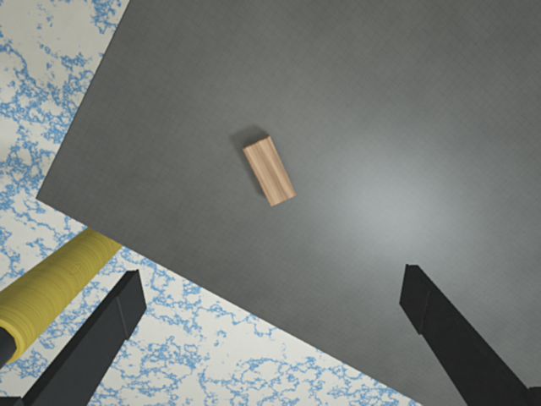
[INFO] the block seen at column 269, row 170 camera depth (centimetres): 32.6
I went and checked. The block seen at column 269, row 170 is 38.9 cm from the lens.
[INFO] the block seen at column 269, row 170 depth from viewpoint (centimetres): 38.9
